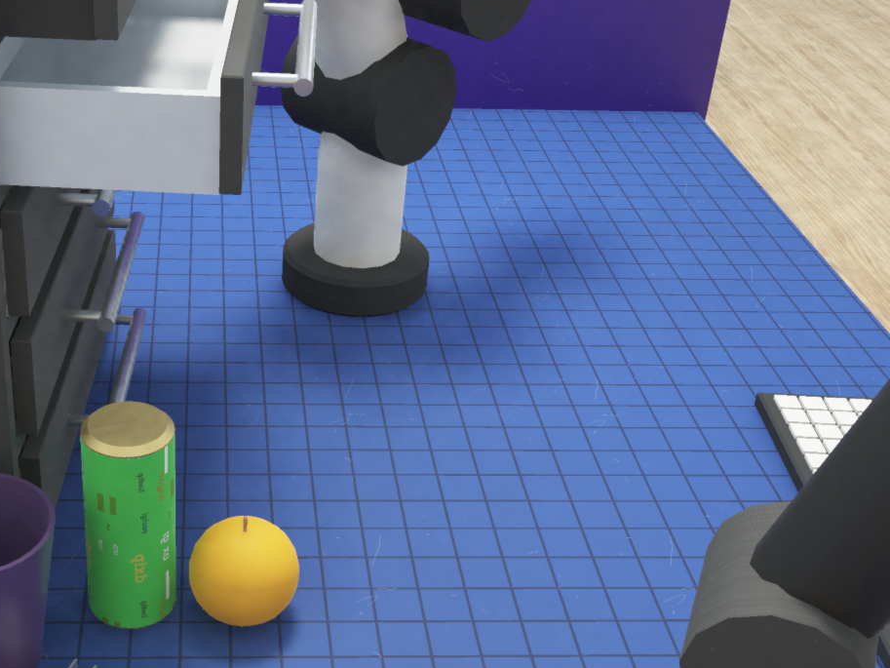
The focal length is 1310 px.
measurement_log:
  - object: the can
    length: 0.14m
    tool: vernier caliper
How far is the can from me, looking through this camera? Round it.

0.75m

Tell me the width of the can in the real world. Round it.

0.05m

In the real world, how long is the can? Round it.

0.14m

